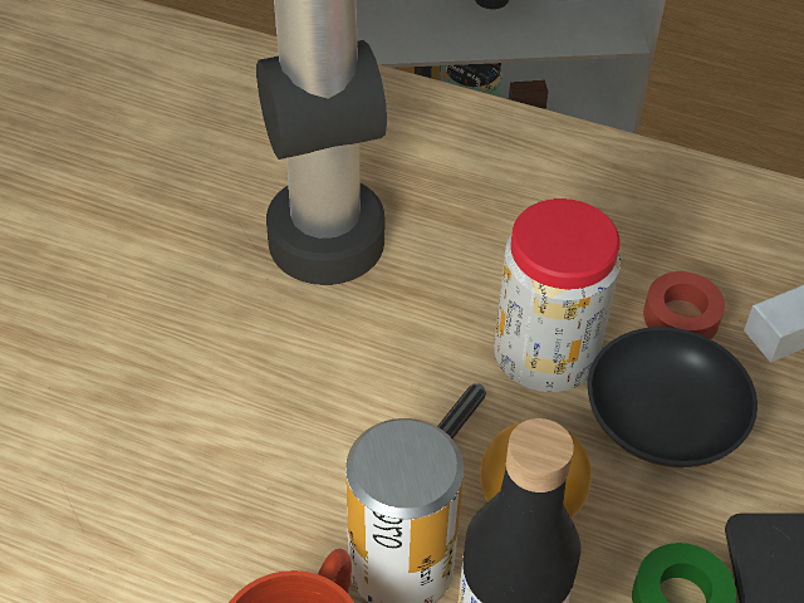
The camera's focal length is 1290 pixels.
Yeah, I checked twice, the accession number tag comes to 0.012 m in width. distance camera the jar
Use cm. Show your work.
Actual size ~ 7.2 cm
Edge pixels: (501, 283), (609, 307)
Size in pixels = sqrt((609 - 501)**2 + (307 - 283)**2) = 111 px
Distance from the camera = focal length * actual size / size in pixels = 1290 * 7.2 / 111 = 83.7 cm
